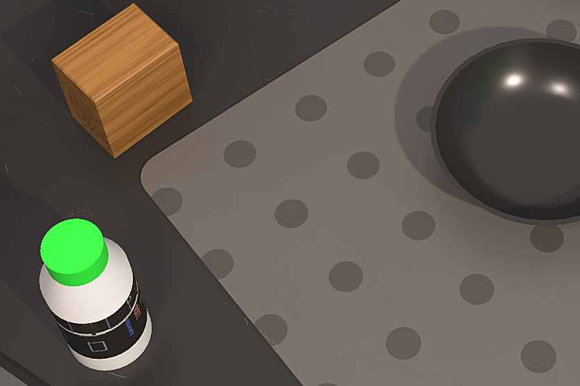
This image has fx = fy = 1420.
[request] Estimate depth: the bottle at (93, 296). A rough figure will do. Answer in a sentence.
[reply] The bottle at (93, 296) sits about 69 cm away.
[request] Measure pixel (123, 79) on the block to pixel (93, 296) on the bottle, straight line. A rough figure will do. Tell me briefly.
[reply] ~14 cm
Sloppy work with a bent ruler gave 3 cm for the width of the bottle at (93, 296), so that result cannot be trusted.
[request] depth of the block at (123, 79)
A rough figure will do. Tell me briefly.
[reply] Around 78 cm.
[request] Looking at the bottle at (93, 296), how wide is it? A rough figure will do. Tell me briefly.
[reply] Just about 4 cm.
